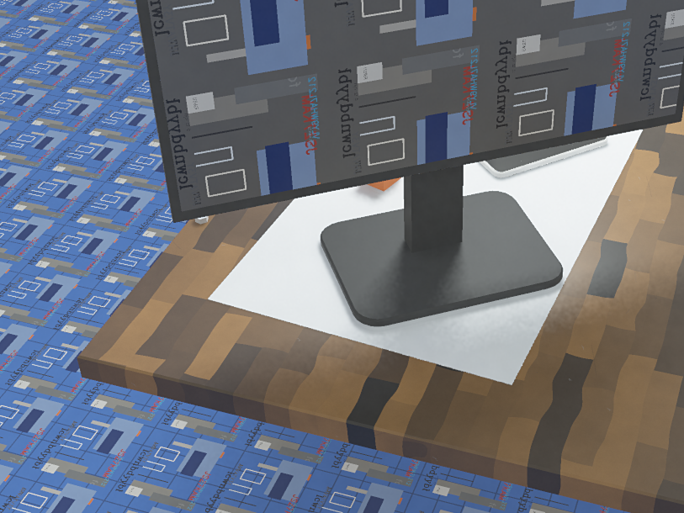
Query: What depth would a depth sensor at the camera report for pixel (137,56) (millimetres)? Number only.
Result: 3236
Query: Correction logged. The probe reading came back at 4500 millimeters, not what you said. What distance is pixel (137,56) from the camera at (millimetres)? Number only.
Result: 4500
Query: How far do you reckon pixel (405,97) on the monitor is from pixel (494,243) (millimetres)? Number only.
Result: 293
